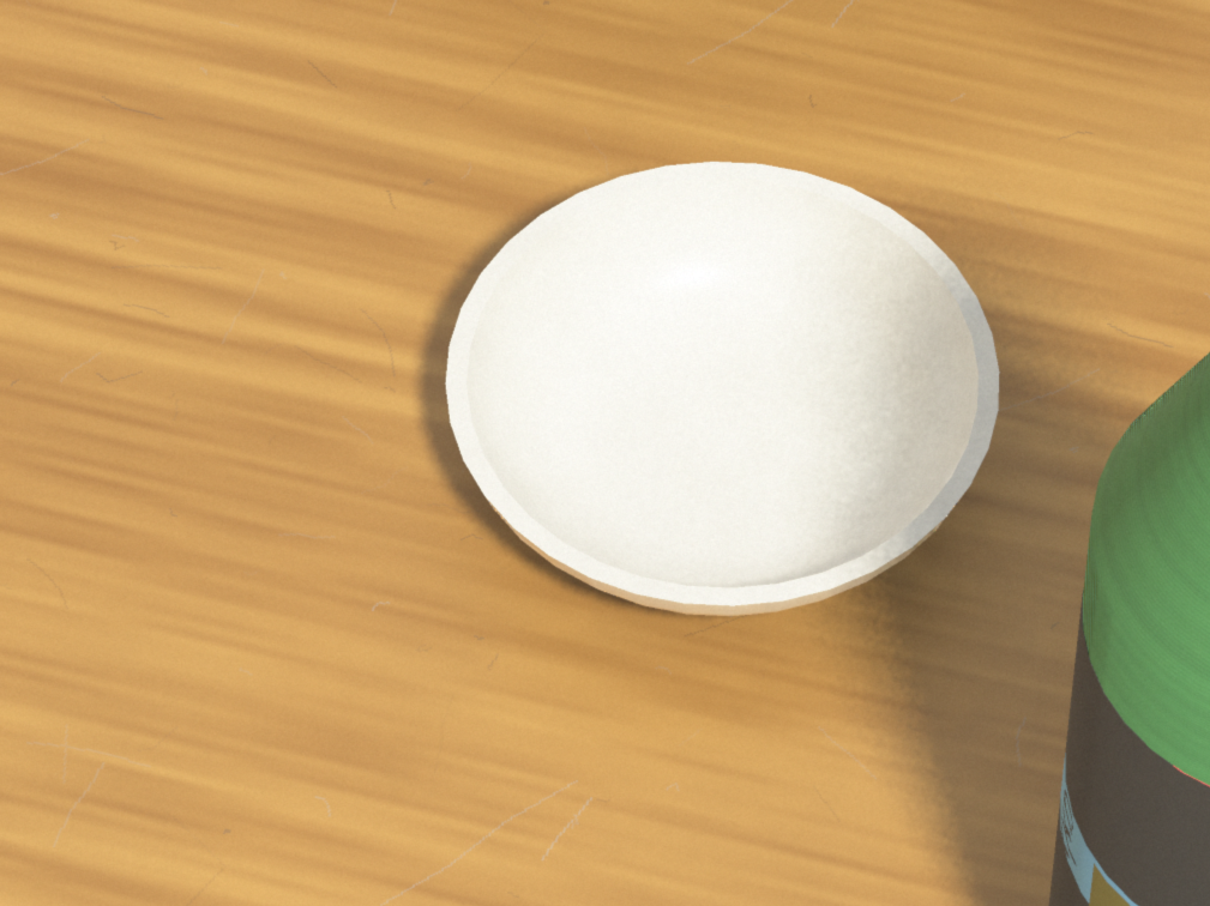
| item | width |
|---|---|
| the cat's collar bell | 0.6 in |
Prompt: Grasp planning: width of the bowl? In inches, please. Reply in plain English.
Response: Width-wise, the bowl comes in at 3.1 in.

